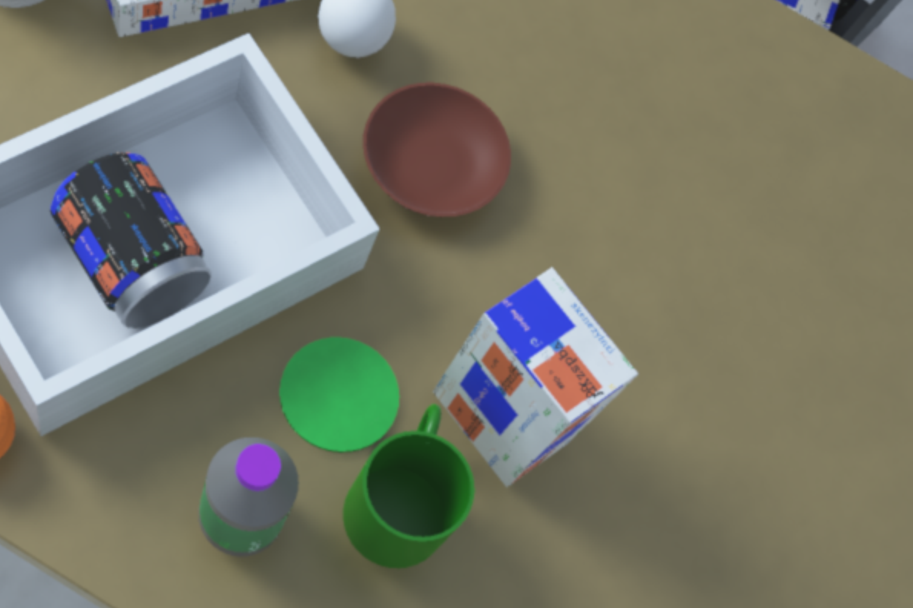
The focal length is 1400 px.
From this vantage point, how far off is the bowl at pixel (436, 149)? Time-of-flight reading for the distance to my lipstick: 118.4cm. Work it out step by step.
Physical size ≈ 12.6 cm
Endpoints: (364, 149), (510, 149)
Size in pixels = 510 - 364 = 146 px
Depth = focal length · physical size / size in pixels = 1400 · 12.6 / 146 = 120.8 cm
